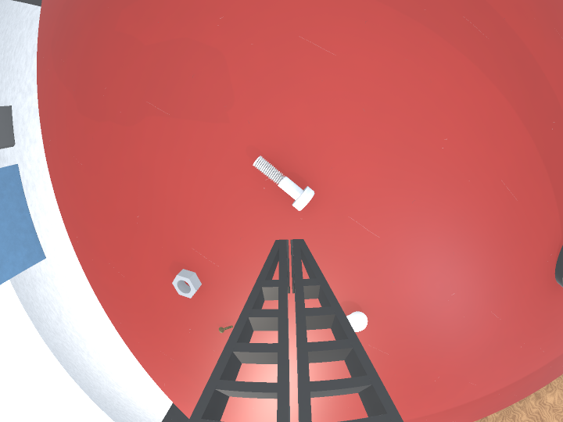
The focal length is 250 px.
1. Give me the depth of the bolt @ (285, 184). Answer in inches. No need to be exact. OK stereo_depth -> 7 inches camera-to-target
7
